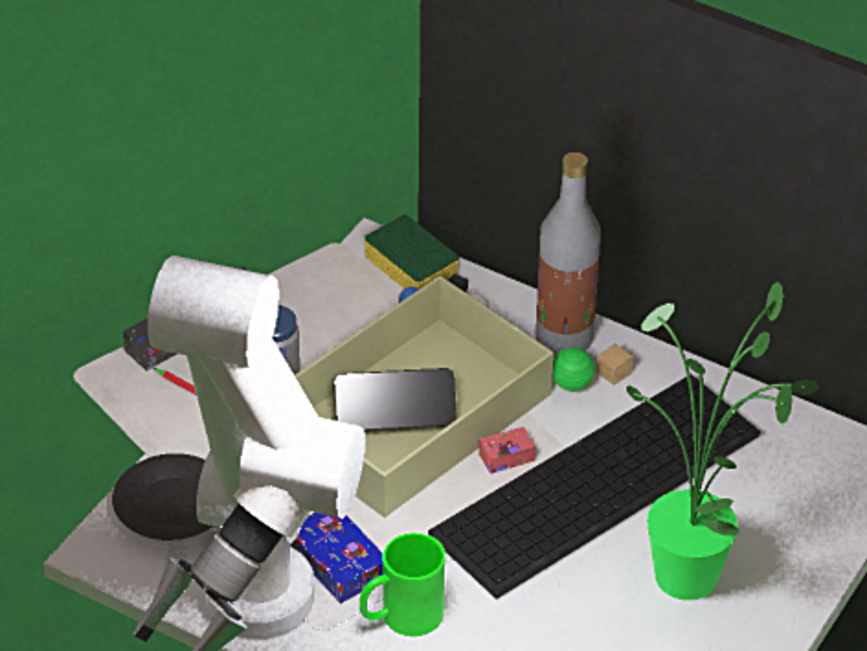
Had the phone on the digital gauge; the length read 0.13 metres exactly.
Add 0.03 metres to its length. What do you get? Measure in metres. That would be 0.16 metres.
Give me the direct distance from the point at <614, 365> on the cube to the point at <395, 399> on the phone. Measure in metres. 0.25 metres
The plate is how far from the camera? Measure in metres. It's 2.96 metres away.
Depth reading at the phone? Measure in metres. 3.02 metres from the camera.
